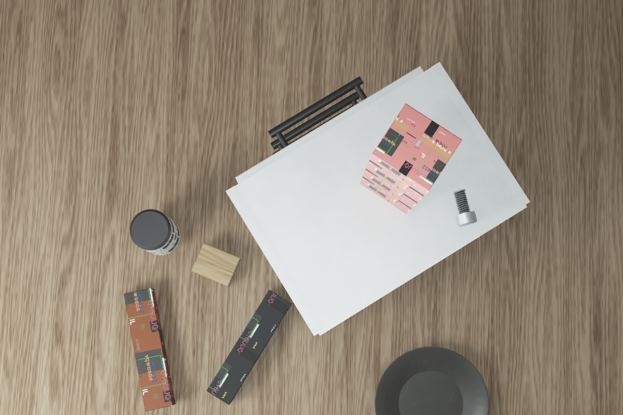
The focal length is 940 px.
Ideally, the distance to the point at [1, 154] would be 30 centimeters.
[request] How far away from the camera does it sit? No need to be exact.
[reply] 163 centimeters
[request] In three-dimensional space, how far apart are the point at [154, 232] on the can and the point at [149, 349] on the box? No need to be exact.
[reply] 21 centimeters
